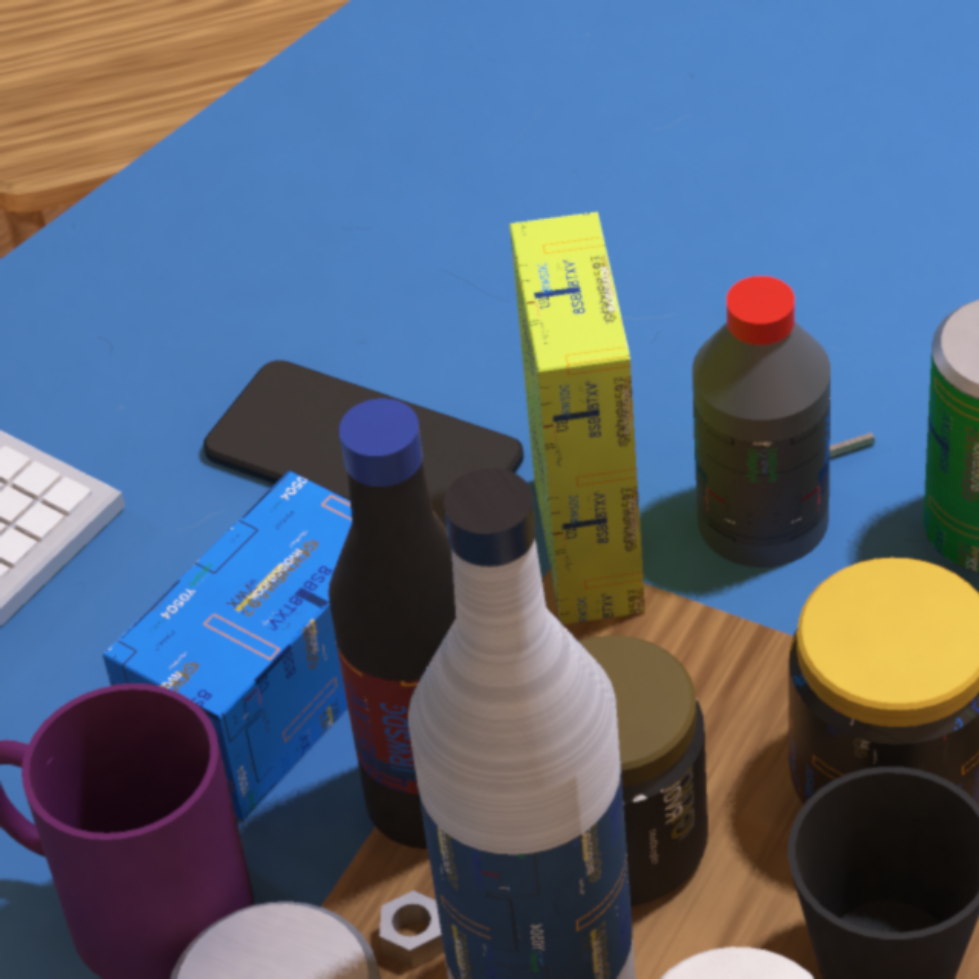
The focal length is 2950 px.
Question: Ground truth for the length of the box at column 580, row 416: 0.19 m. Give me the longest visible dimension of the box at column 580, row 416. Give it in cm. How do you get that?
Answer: Physical span = 19.0 cm (given)
There's nothing to calculate: the length is 19.0 cm.
